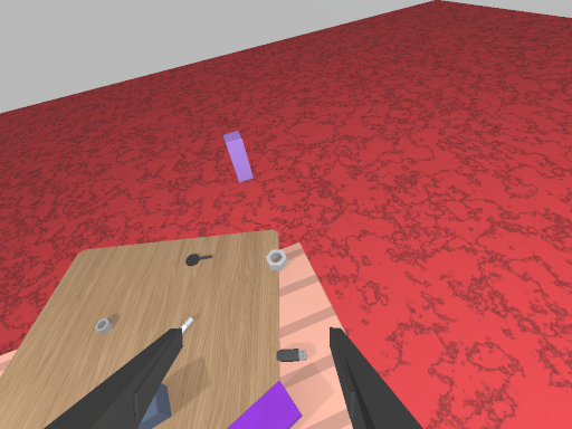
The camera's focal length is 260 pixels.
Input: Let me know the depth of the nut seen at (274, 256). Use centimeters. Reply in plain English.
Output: The distance from the camera to the nut seen at (274, 256) is 46.2 centimeters.
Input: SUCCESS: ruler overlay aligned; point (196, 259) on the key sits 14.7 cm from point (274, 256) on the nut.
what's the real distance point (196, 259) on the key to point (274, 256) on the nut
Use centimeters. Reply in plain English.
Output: Point (196, 259) on the key and point (274, 256) on the nut are 14.7 centimeters apart.
